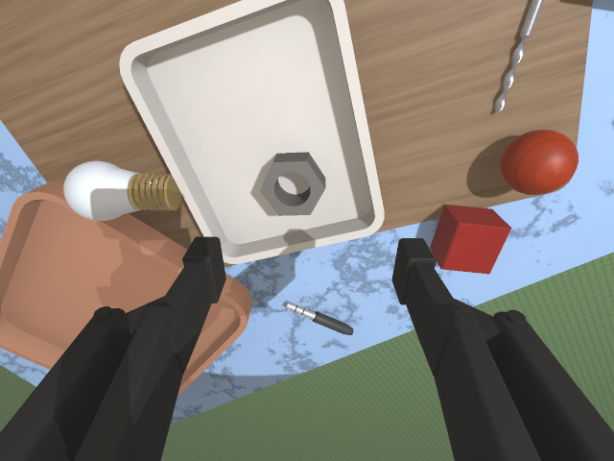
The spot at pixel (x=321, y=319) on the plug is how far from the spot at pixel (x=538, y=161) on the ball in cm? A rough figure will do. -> 20 cm
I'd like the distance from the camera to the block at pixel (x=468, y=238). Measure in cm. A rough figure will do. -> 22 cm
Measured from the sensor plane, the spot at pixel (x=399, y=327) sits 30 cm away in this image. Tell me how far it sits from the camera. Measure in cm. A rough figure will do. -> 30 cm
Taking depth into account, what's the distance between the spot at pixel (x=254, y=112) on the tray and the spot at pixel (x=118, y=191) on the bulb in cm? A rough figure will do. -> 10 cm
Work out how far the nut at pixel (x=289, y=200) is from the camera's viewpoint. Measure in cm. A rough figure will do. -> 22 cm
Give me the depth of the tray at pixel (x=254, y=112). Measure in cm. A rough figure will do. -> 21 cm
